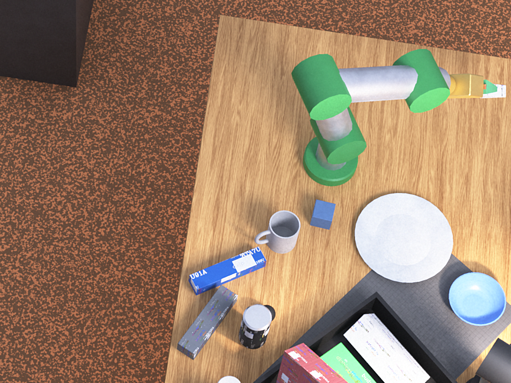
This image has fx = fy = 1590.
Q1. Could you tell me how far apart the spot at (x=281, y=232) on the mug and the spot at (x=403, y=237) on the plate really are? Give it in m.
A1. roughly 0.3 m

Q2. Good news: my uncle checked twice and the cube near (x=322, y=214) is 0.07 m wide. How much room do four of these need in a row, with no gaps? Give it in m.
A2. 0.28 m

